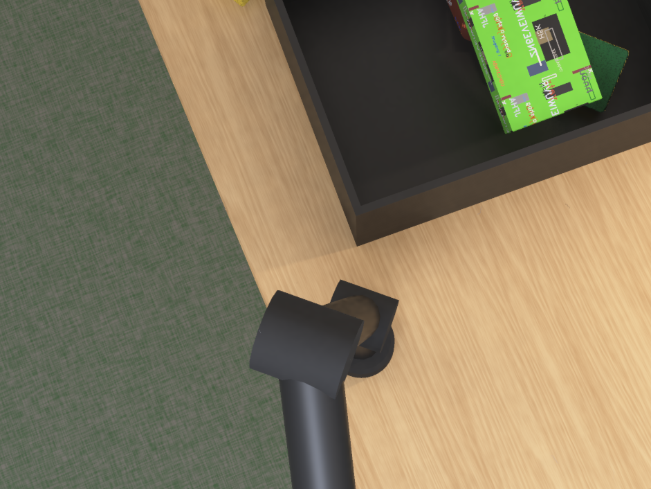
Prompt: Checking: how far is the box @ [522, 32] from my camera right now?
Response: ~1.22 meters

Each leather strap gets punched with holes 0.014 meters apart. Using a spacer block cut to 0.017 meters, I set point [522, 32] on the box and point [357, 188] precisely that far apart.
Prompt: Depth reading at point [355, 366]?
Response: ~1.23 meters

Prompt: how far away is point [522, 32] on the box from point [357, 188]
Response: I think there's been a mix-up: it looks like 0.24 meters, not 0.017 meters.

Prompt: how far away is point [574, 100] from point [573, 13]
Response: ~0.17 meters

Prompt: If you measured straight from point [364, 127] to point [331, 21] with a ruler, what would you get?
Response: ~0.13 meters

